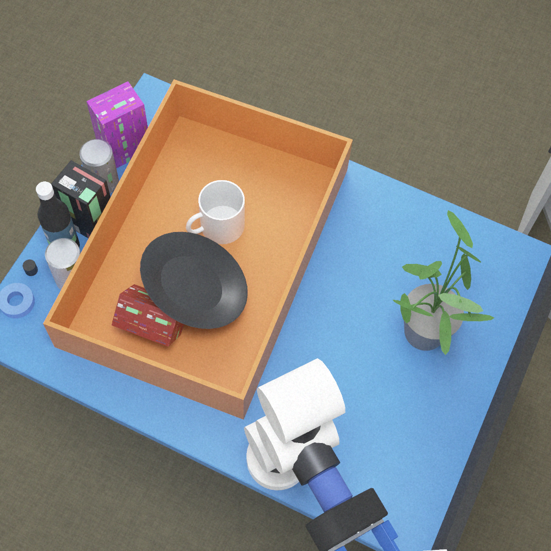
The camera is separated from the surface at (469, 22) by 3.08 metres.
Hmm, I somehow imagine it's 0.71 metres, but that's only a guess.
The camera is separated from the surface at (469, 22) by 3.08 metres.
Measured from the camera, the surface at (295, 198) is 2.05 metres away.
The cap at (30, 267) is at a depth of 1.94 metres.
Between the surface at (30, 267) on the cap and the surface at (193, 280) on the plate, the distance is 0.34 metres.
